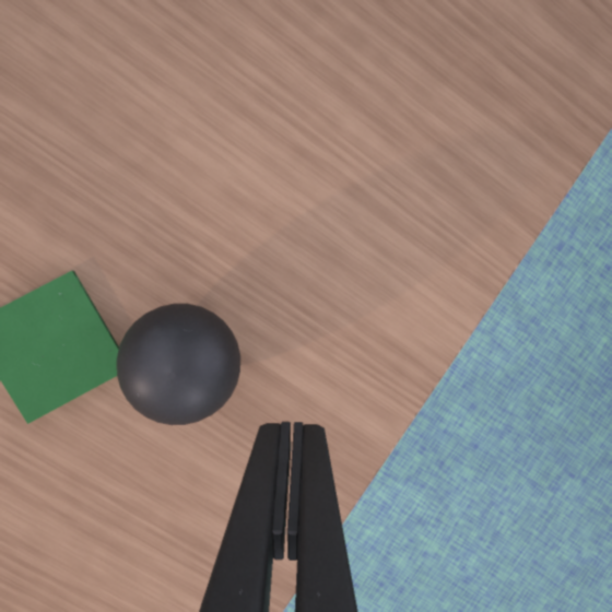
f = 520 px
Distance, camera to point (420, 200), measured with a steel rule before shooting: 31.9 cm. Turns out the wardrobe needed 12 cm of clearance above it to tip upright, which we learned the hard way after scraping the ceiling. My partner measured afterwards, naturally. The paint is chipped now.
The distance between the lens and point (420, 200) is 31.9 cm.
